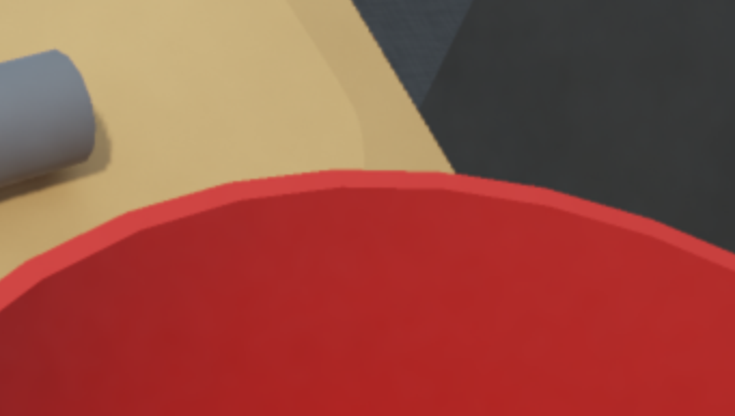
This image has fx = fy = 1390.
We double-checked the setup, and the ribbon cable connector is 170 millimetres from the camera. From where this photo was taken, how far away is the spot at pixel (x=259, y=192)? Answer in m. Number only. 0.173
